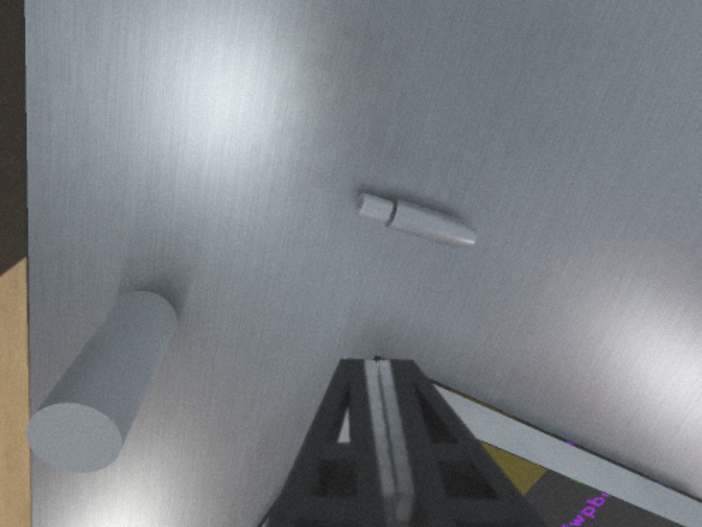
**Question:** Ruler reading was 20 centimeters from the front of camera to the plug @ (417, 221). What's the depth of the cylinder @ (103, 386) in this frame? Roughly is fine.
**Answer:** 16 centimeters.

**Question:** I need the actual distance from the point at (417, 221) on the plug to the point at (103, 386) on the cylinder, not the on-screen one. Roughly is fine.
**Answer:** 13 centimeters.

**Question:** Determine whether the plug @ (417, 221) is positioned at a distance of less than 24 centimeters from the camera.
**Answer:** Yes.

